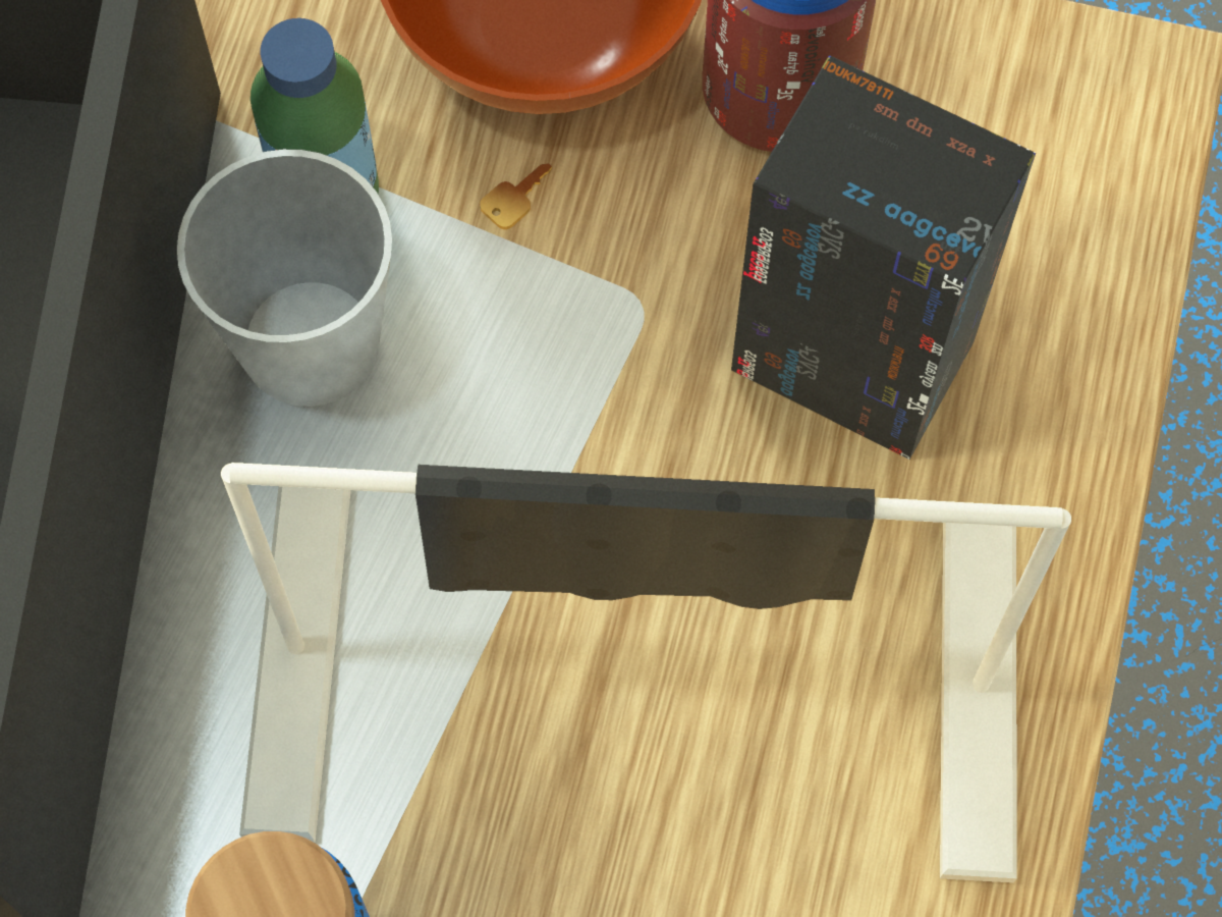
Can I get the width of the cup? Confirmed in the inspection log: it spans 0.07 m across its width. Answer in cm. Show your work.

Real span: about 7.0 cm, as given
So the width is 7.0 cm.
